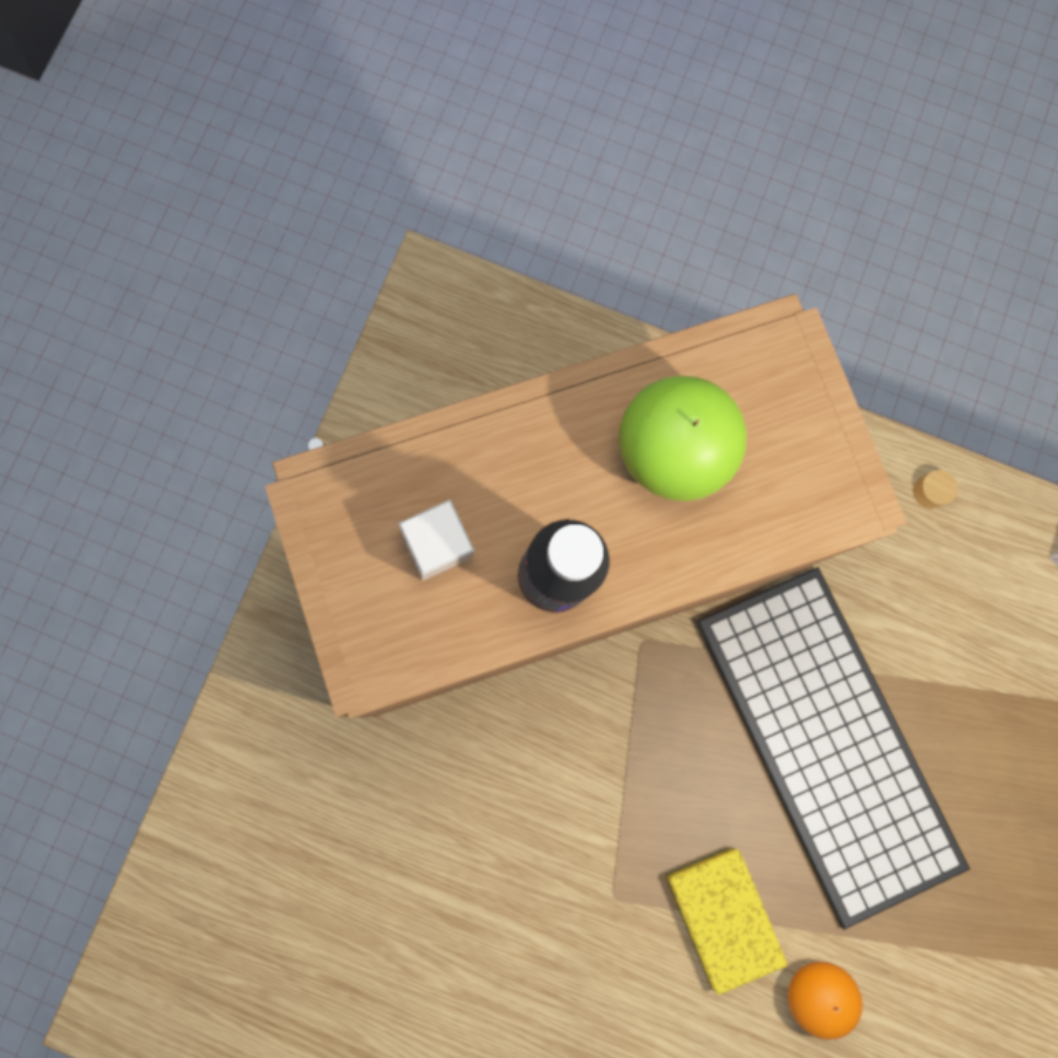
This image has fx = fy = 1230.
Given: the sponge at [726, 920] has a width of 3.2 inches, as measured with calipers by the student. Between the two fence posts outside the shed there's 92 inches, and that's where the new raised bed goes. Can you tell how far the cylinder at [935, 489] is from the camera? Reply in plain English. The cylinder at [935, 489] sits 53.9 inches from the camera.
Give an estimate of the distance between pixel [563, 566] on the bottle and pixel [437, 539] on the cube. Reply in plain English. The vector from pixel [563, 566] on the bottle to pixel [437, 539] on the cube has a length of 5.2 inches.
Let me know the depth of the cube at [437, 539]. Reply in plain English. Relative to the camera, the cube at [437, 539] sits at a depth of 35.7 inches.
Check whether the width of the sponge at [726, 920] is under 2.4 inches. No
